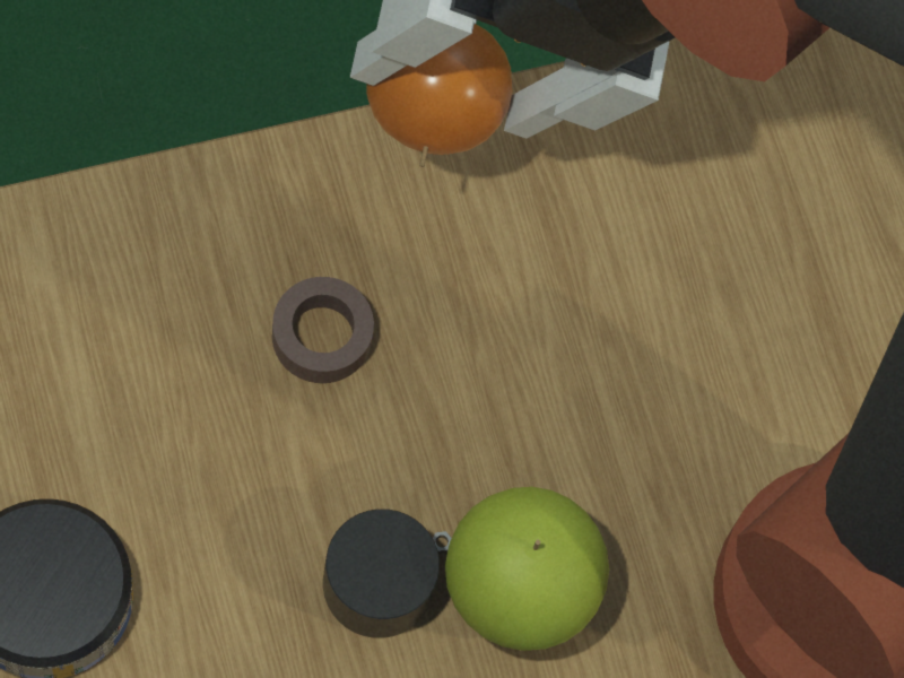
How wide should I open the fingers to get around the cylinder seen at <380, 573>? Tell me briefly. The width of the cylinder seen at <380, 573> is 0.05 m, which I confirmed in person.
0.05 m
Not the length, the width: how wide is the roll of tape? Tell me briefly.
0.05 m
